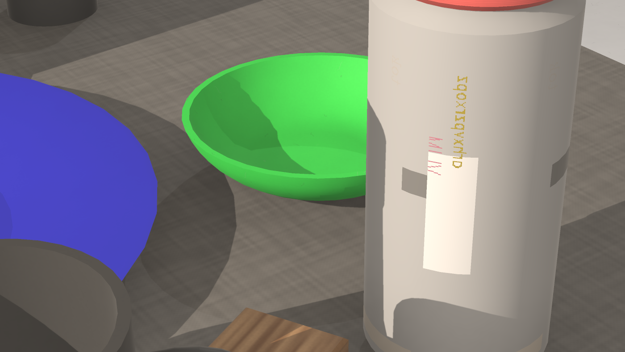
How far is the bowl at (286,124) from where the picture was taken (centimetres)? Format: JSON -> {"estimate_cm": 53.7}
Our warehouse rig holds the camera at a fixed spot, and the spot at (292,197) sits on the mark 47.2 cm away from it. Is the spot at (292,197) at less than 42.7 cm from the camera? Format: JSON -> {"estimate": false}
